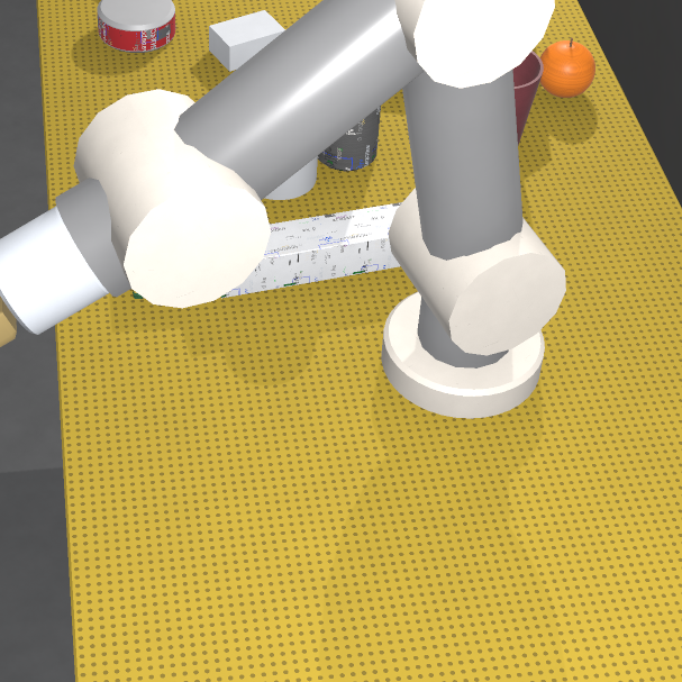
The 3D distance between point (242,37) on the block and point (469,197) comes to 0.58m.
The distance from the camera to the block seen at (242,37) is 1.71m.
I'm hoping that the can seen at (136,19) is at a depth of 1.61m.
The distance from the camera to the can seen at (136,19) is 1.72m.
